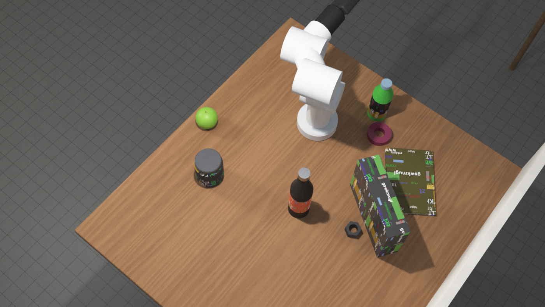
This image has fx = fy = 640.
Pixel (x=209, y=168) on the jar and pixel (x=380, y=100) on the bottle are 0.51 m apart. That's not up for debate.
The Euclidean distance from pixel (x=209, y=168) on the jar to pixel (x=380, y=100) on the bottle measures 0.51 m.
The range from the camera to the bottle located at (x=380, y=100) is 1.76 m.
